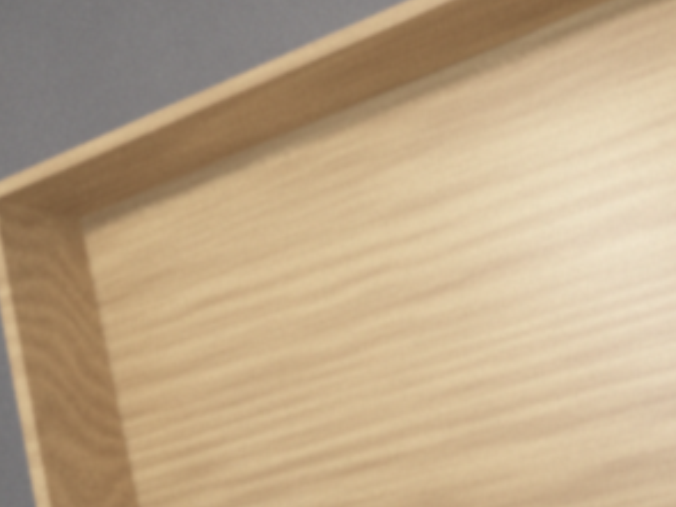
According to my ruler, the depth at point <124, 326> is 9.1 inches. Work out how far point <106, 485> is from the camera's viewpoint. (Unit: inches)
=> 8.5
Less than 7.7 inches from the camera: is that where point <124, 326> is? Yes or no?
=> no
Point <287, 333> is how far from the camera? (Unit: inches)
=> 8.4
